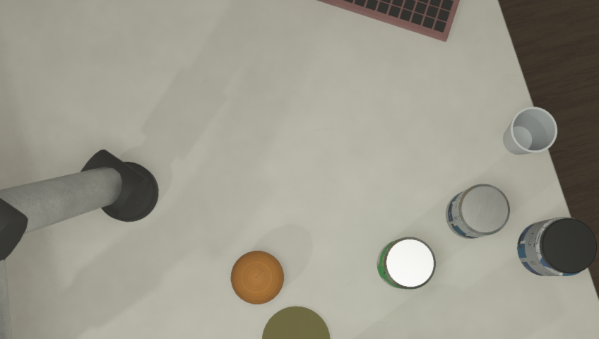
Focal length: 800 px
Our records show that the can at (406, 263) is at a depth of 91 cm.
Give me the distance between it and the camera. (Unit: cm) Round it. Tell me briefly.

The stated value is 91 cm.

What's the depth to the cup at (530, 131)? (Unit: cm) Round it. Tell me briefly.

It's 101 cm away.

